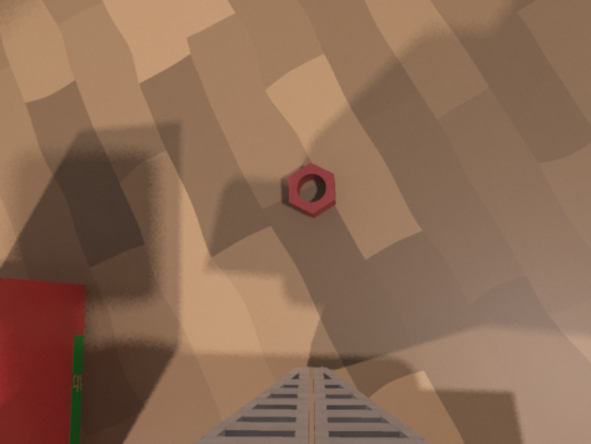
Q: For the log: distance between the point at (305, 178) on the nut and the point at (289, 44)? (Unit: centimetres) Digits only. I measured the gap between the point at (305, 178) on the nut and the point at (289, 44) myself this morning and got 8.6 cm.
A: 8.6
